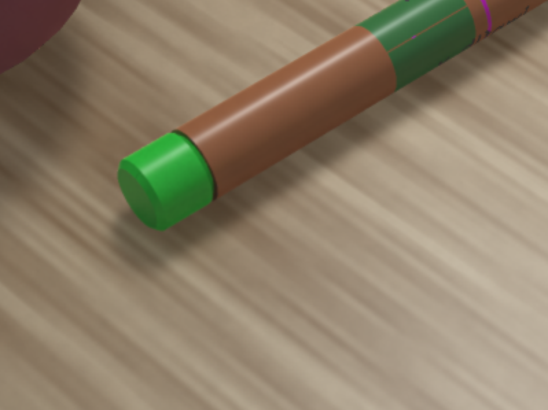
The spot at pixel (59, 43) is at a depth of 312 mm.
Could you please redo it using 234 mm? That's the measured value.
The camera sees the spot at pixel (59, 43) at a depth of 234 mm.
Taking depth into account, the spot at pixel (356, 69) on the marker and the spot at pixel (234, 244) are 25 mm apart.
